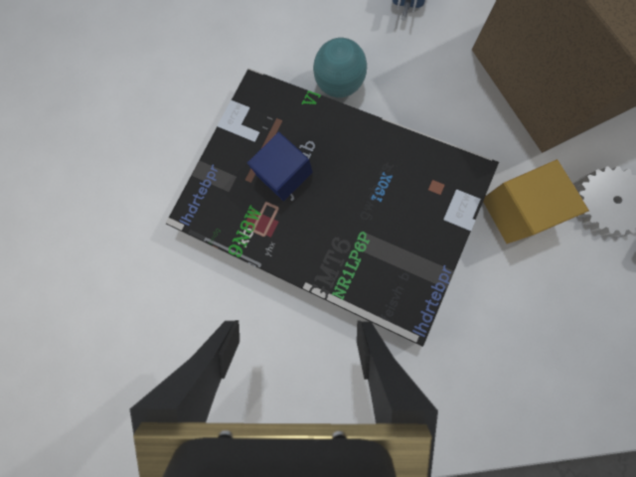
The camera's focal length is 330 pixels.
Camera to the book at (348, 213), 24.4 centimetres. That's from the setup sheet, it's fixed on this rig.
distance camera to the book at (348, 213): 24.4 centimetres
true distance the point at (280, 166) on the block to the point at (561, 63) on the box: 18.9 centimetres
